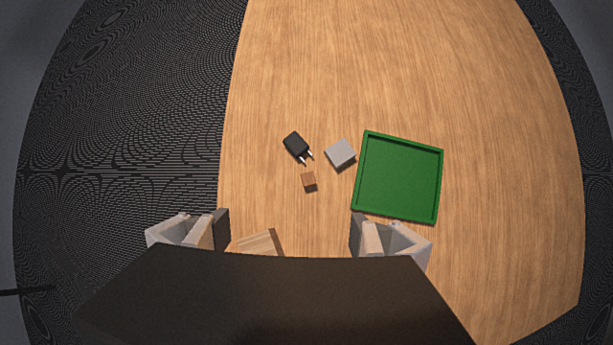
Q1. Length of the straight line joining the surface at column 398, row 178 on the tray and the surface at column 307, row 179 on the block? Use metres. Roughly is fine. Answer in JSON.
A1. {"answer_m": 0.18}

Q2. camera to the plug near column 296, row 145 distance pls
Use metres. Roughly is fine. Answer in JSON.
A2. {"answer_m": 0.43}

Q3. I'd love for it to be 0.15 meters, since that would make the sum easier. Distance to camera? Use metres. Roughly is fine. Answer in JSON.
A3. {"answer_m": 0.43}

